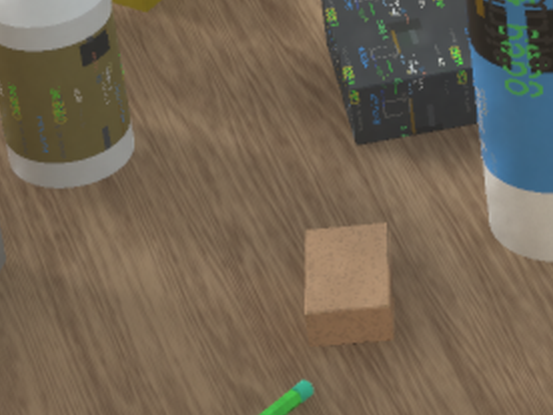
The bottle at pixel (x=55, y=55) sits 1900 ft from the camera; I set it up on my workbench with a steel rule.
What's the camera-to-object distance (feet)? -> 1900 ft can't be right. It looks like about 6.9 ft.
